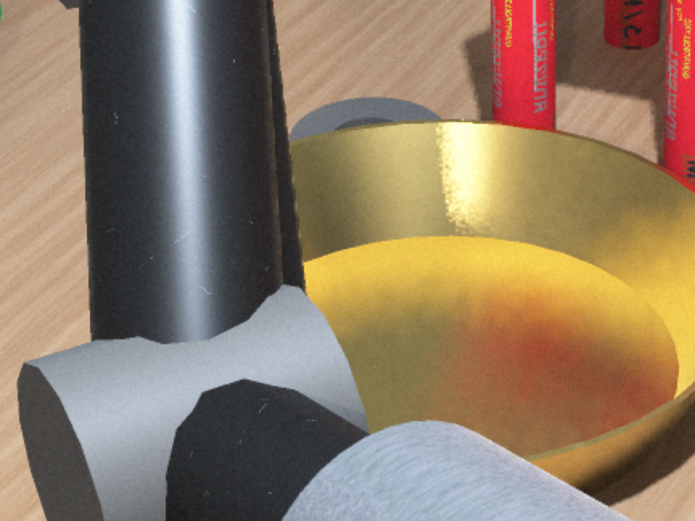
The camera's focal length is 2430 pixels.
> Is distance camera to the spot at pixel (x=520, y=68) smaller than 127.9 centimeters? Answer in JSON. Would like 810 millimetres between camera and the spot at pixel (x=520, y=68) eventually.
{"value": true}
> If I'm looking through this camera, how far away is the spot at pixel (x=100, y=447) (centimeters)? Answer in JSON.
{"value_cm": 48}
